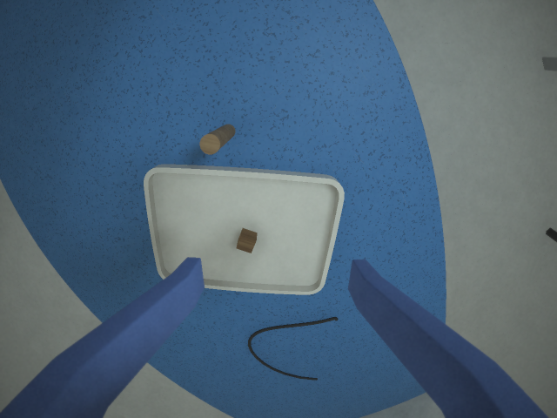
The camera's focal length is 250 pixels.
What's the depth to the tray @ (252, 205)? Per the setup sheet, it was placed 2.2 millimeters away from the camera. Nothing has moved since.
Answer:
2.2 millimeters can't be right. It looks like about 306 millimeters.
